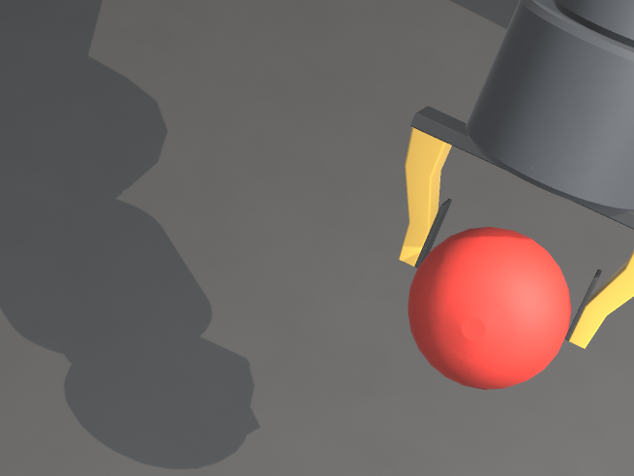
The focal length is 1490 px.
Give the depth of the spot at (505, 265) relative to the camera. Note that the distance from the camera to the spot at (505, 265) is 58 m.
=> It looks closer to 58.2 cm, so I'd double-check that 58 m.
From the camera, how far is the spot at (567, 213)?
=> approximately 87.5 cm
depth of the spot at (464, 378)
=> approximately 59.6 cm
